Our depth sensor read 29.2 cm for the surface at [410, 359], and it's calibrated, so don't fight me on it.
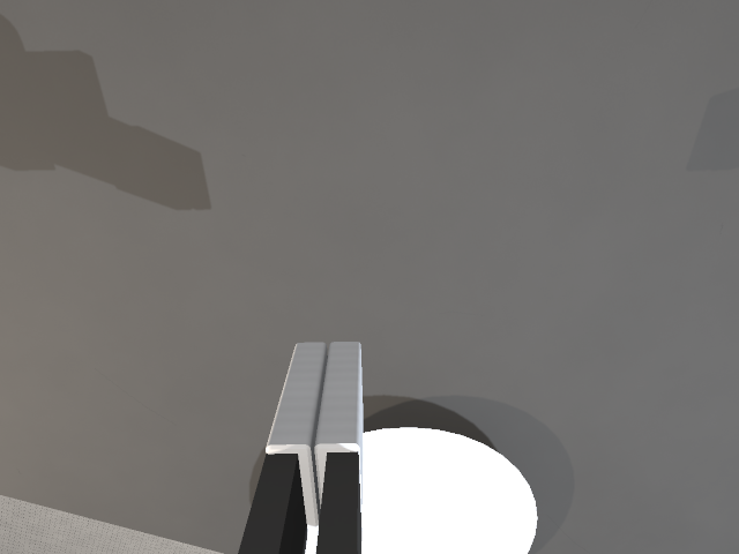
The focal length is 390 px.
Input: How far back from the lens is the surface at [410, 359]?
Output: 29.2 cm
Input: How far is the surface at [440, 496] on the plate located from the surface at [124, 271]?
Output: about 31.1 cm
